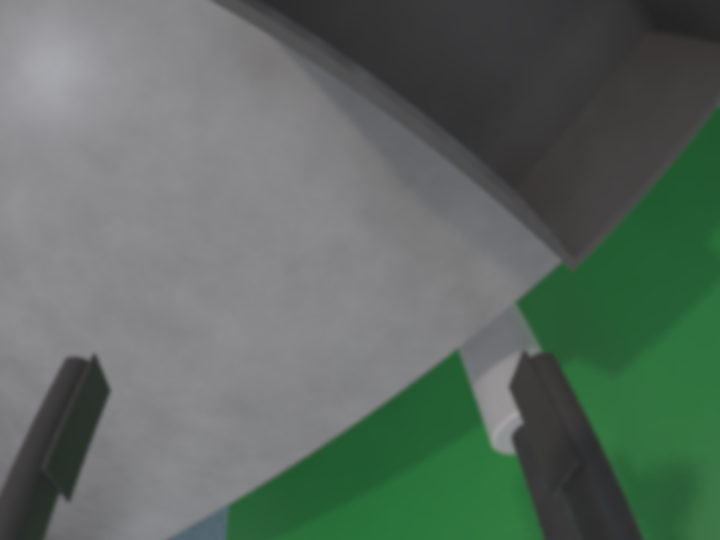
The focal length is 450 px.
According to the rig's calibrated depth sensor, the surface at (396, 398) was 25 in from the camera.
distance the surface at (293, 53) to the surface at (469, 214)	4 in
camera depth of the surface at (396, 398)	25 in
